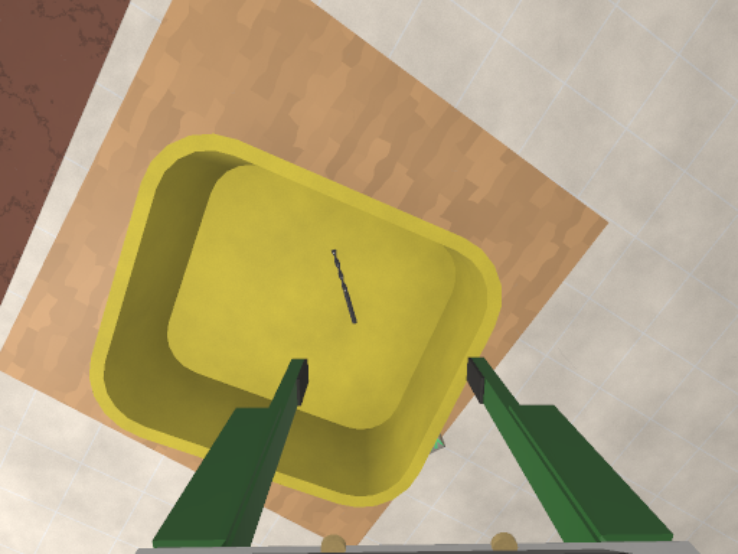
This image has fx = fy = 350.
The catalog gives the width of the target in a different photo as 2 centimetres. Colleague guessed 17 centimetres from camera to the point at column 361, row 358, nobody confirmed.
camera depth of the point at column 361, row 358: 26 centimetres
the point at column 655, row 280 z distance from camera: 25 centimetres
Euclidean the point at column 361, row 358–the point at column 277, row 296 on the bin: 7 centimetres
